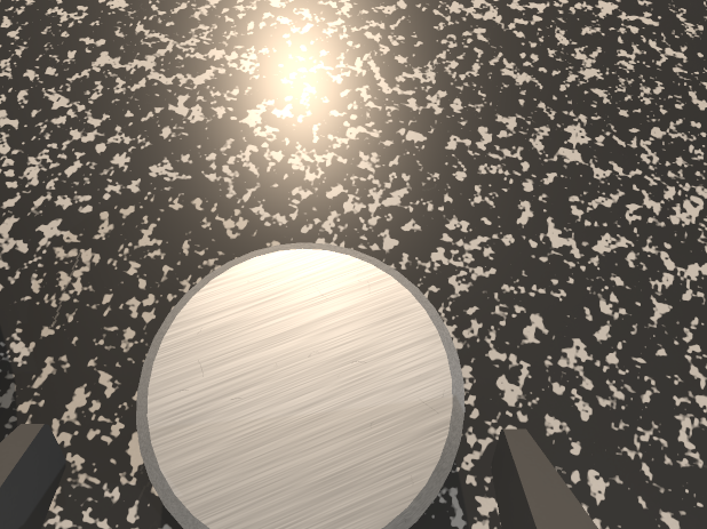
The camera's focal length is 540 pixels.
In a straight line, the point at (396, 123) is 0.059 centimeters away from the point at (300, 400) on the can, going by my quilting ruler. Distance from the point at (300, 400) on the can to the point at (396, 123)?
That 0.059 centimeters doesn't fit this picture. I'd estimate 12.5 centimeters.
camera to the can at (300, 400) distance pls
13.6 centimeters.
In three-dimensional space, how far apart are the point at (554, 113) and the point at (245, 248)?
13.6 centimeters.
